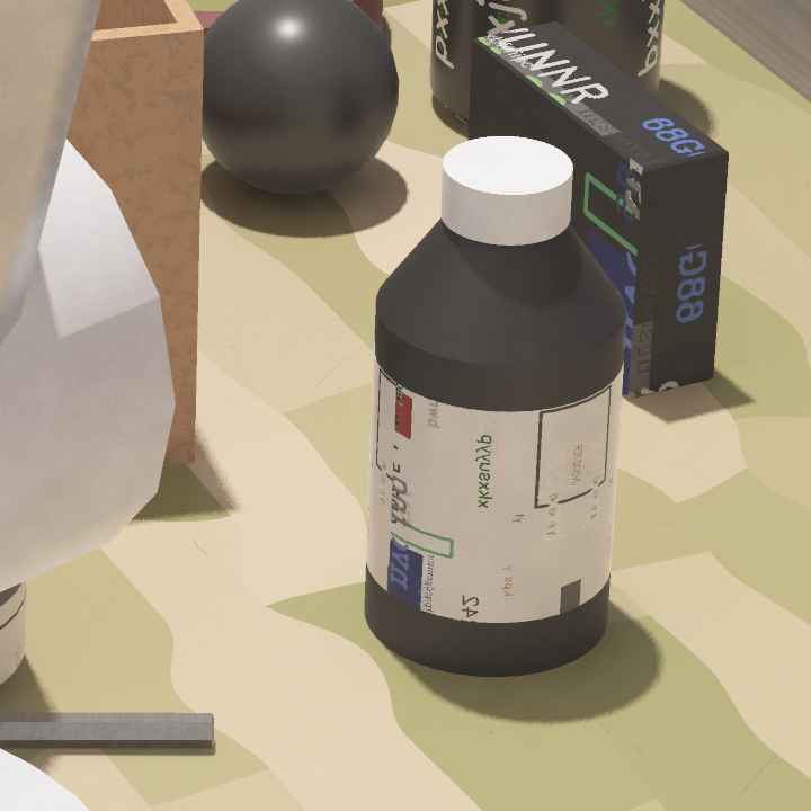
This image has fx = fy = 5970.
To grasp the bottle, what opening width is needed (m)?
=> I'd put it at 0.06 meters.
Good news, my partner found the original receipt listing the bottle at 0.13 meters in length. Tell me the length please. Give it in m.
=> It's 0.13 meters long.
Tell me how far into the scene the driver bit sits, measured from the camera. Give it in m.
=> The depth is 1.39 meters.
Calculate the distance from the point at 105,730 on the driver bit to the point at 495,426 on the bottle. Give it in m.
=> It comes to 0.12 meters.
